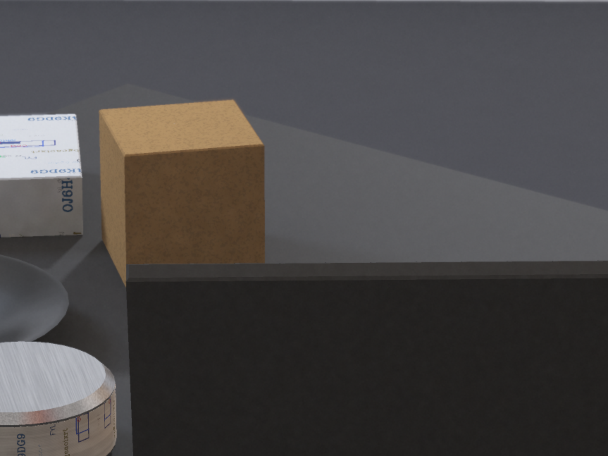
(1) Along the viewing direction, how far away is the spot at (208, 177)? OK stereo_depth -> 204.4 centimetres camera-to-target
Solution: 204.4 centimetres
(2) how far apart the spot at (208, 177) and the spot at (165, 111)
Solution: ~7.8 centimetres
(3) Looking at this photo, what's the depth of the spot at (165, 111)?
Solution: ~210.3 centimetres
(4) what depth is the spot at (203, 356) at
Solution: ~151.6 centimetres
